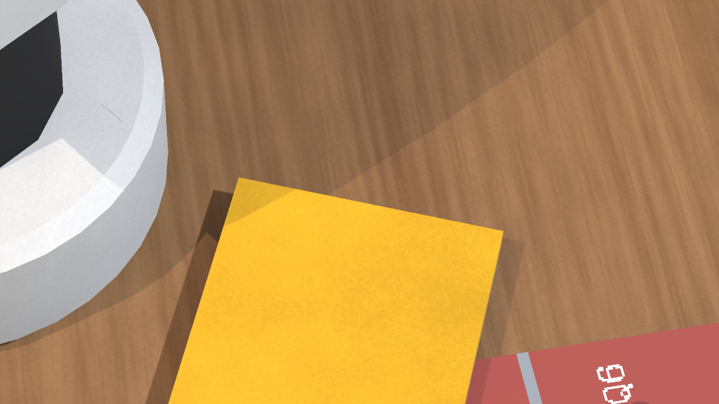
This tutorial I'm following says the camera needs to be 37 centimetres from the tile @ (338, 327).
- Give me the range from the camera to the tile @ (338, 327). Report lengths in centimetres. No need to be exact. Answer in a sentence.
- I'd estimate 49 centimetres.
